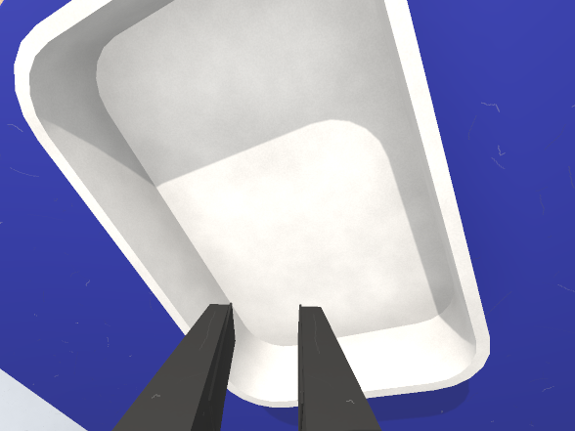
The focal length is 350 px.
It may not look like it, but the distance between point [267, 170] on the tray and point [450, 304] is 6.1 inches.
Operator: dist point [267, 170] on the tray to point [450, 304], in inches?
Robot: 6.1 inches
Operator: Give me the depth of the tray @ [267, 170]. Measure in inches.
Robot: About 8.4 inches
